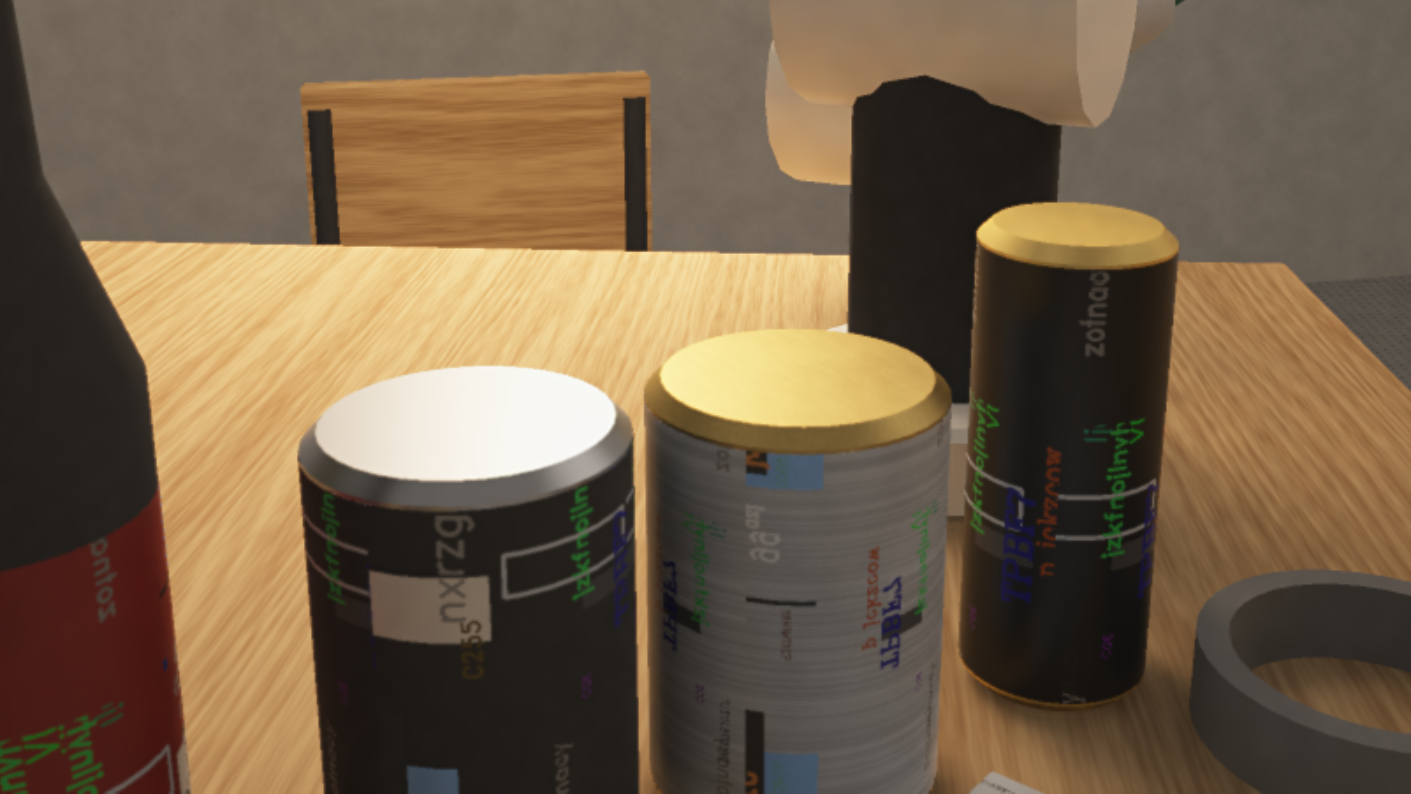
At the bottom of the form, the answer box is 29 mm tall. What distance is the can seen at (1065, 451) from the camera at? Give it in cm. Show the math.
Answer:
Physical size ~ 13.9 cm
Edges: (1050, 710), (1080, 202)
Apparent size = sqrt((1080 - 1050)**2 + (710 - 202)**2) = 509 px
Focal length ~ 1550 px
Depth = focal length * physical size / apparent size = 1550 * 13.9 / 509 = 42.3 cm
